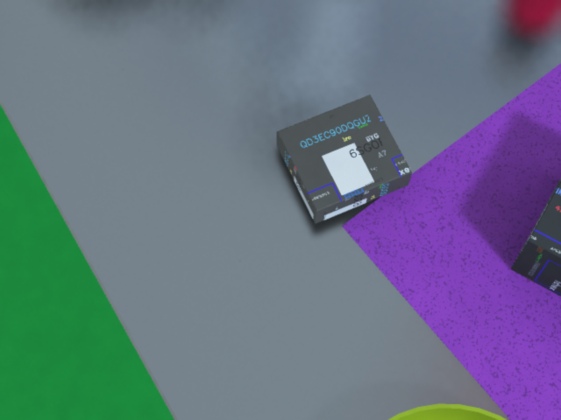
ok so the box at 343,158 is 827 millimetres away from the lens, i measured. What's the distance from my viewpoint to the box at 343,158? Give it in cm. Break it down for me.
Depth ≈ 82.7 cm (your figure)
So the depth is 82.7 cm.
